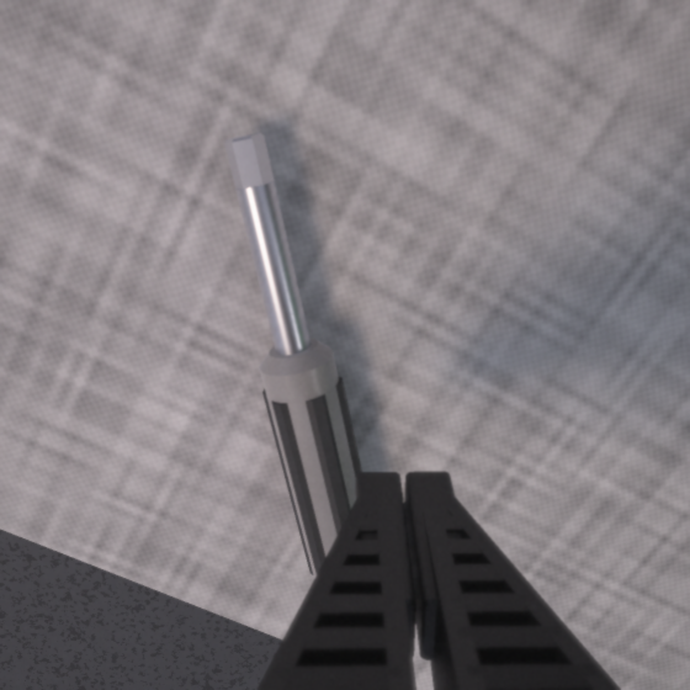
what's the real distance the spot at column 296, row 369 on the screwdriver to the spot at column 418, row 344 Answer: about 3.5 centimeters
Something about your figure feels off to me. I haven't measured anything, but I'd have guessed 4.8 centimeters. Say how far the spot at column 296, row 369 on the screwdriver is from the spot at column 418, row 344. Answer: about 3.5 centimeters
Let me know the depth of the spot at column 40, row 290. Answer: about 15.5 centimeters
